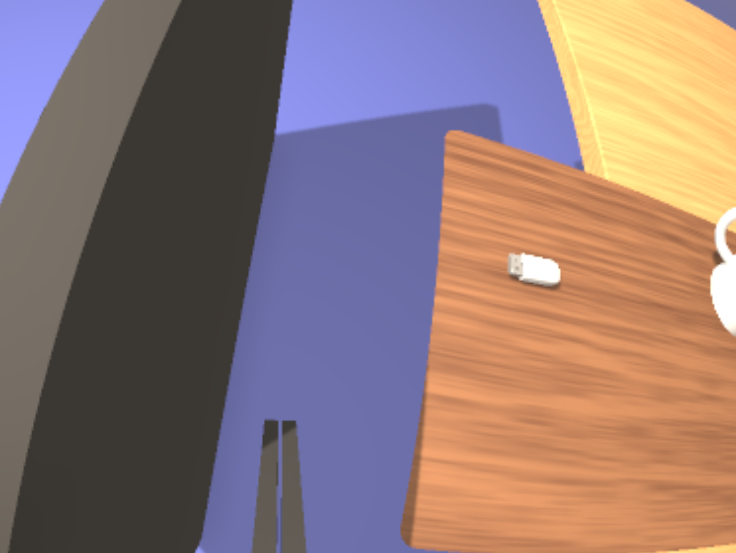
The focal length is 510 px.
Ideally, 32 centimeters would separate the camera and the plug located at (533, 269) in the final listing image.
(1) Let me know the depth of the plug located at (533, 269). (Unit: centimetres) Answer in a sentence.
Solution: The plug located at (533, 269) is at a depth of 32.6 centimeters.
